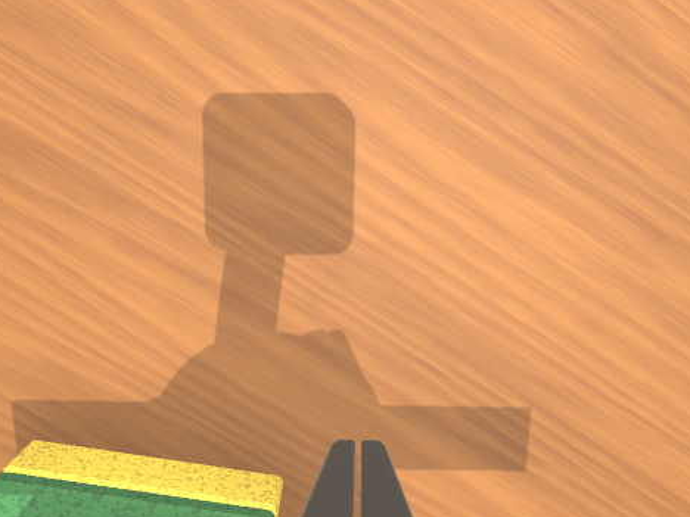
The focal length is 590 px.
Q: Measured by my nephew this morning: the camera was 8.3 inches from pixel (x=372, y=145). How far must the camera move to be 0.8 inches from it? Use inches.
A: 7.5 inches
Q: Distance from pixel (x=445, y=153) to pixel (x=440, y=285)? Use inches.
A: Around 2 inches
